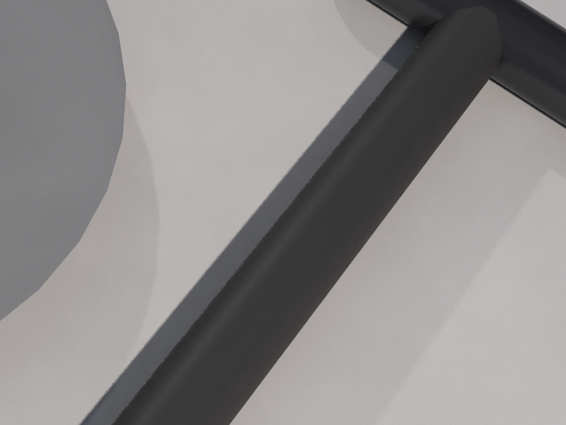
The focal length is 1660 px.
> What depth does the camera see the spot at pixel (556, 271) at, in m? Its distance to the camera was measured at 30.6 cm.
0.306 m
